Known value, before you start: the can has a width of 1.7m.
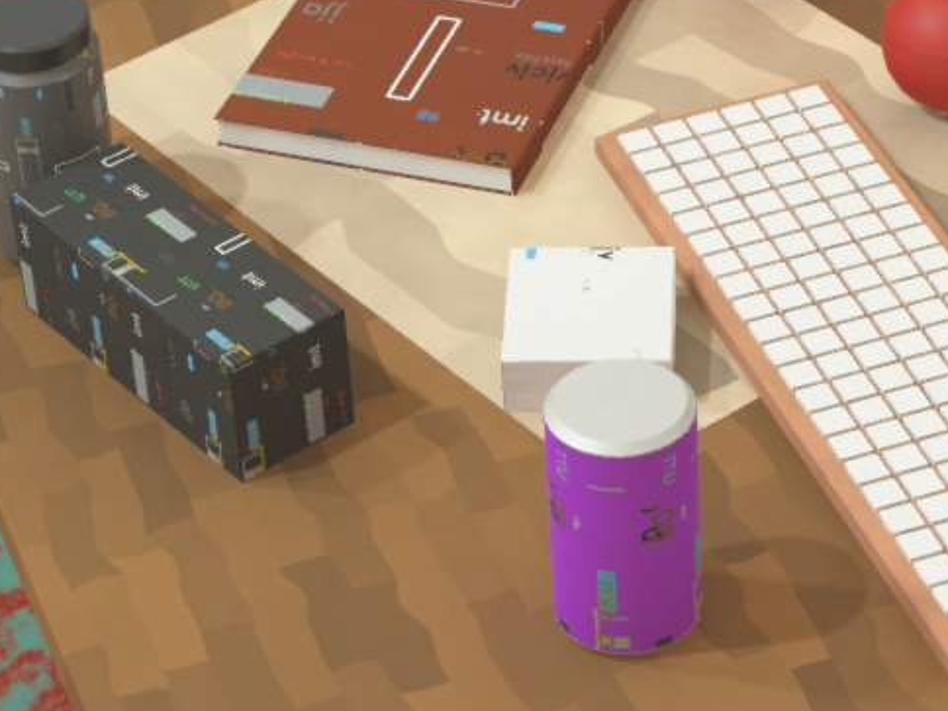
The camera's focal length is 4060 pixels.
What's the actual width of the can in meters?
1.7m can't be right. It looks like about 0.06m.
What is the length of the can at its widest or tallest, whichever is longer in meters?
approximately 0.13m
